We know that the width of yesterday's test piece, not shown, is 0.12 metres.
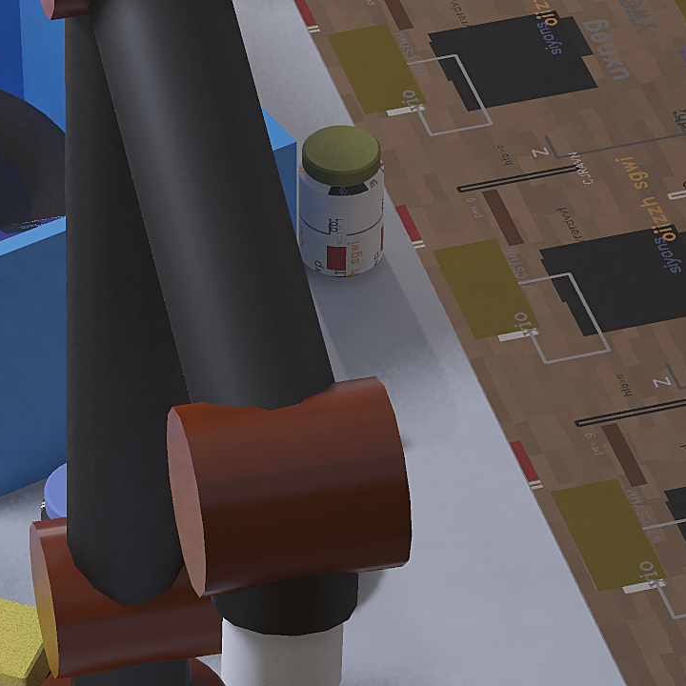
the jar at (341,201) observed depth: 3.65 metres
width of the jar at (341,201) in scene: 0.06 metres
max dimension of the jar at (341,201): 0.11 metres
